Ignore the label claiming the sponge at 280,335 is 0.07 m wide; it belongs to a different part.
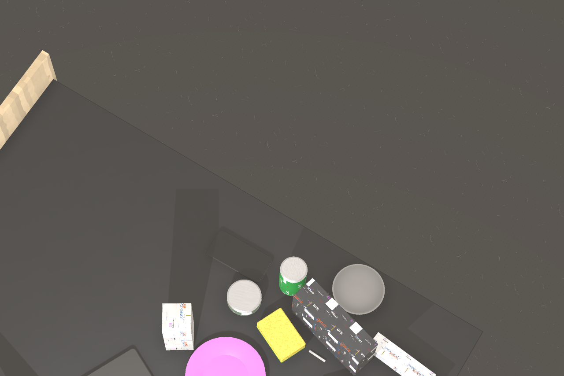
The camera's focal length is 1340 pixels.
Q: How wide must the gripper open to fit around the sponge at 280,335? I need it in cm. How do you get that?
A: Distance from the camera ≈ 322.9 cm
Endpoints: (268, 344), (293, 326)
Size in pixels = √((293 − 268)² + (344 − 326)²) = 31 px
Actual size = distance from the camera × size in pixels / focal length = 322.9 × 31 / 1340 = 7.5 cm
